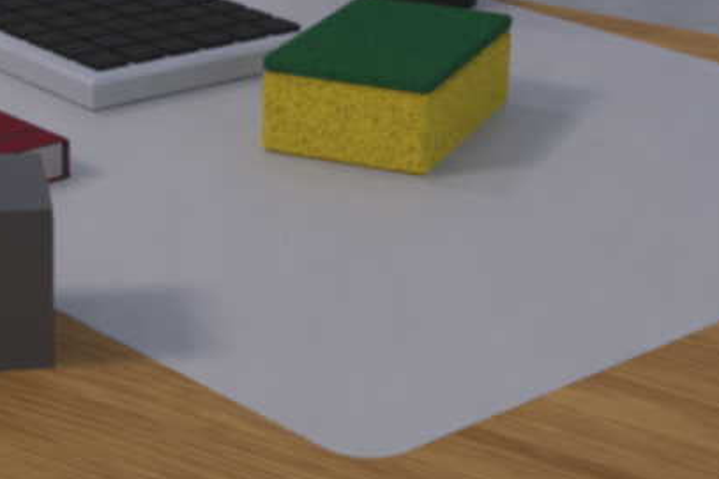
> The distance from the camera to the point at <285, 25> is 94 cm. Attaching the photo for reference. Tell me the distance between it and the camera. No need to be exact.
94 cm
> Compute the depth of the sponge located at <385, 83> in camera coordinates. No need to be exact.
around 80 cm
